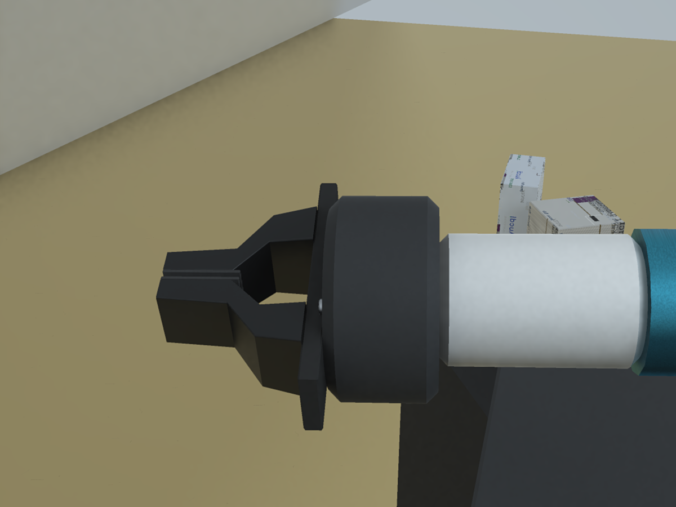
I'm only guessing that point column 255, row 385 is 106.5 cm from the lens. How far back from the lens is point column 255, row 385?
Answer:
218.3 cm
